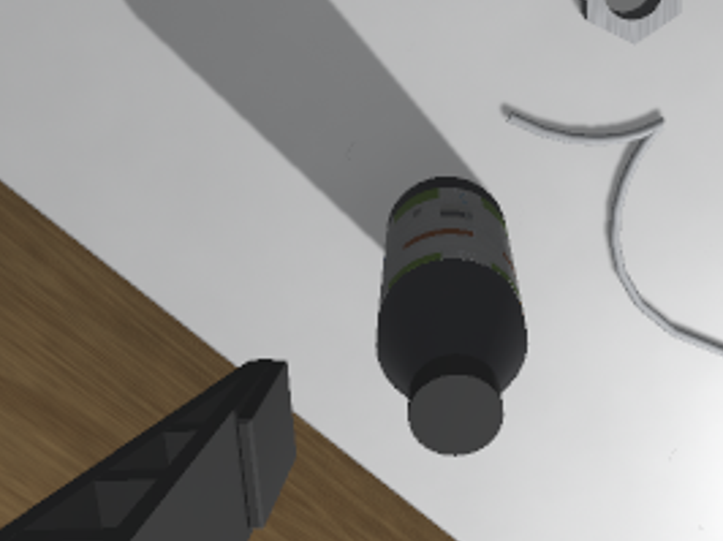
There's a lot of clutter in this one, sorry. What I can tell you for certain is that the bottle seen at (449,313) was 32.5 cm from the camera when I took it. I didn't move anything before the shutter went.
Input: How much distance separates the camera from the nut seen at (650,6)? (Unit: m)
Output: 0.382
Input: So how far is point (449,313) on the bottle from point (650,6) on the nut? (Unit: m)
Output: 0.161
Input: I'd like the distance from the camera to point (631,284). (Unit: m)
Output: 0.443
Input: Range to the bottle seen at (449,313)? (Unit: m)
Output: 0.325
